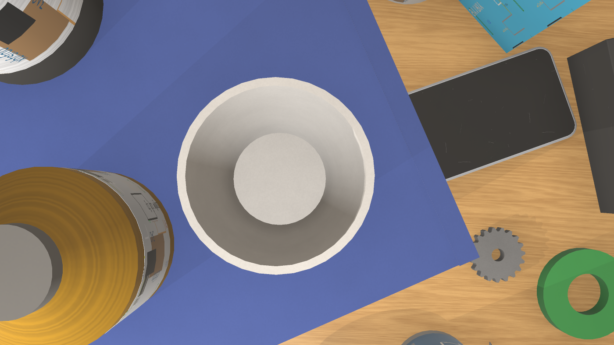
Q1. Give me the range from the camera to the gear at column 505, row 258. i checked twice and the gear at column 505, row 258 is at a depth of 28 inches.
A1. 28 inches

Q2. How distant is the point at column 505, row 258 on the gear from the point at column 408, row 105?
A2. 12.4 inches

